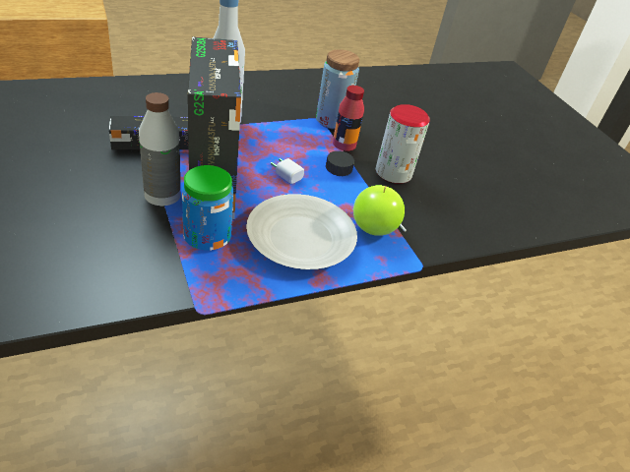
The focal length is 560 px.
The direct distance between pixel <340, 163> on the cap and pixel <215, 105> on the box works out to 30 centimeters.
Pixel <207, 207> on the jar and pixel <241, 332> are 107 centimeters apart.
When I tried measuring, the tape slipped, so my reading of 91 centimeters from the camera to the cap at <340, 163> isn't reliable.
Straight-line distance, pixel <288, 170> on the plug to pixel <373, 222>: 18 centimeters.
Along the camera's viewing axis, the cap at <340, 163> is 95 centimeters out.
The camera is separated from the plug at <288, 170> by 91 centimeters.
